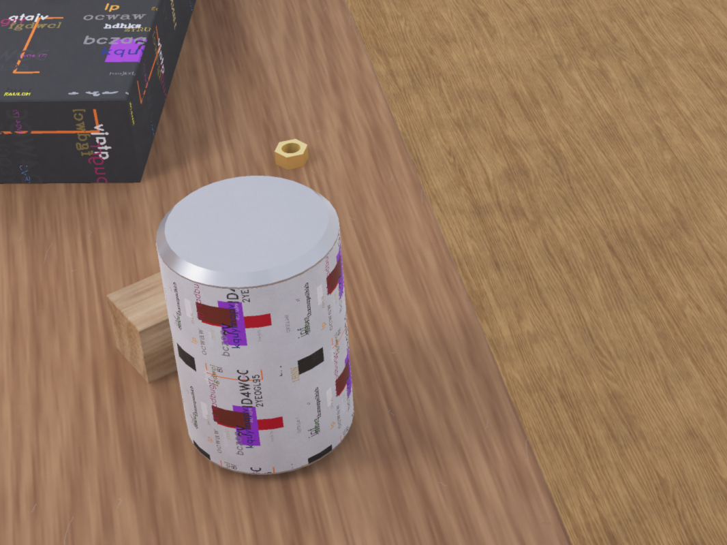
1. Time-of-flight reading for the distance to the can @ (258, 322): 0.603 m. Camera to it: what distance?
0.603 m.
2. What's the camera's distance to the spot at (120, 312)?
Approx. 0.702 m.
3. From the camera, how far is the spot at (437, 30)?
Approx. 2.783 m.
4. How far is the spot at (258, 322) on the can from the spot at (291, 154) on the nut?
Approx. 0.248 m.
